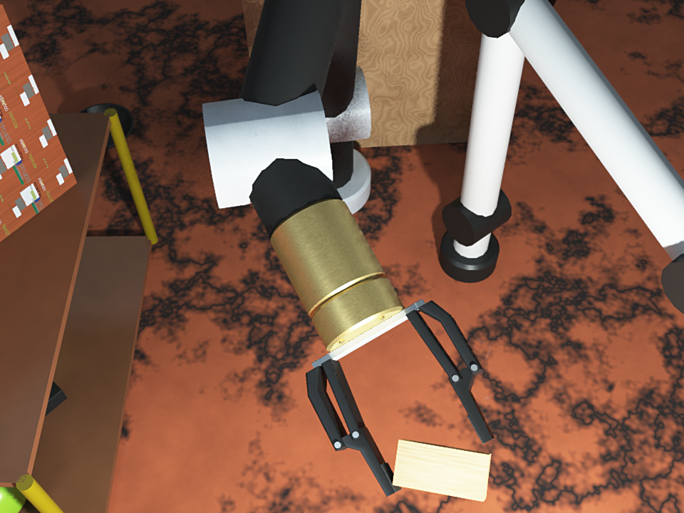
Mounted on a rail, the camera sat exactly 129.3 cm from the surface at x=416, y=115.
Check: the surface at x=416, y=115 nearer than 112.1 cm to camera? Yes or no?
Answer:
no
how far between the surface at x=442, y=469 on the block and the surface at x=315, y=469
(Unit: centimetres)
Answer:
37.1 cm
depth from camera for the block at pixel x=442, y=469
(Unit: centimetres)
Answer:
67.8 cm
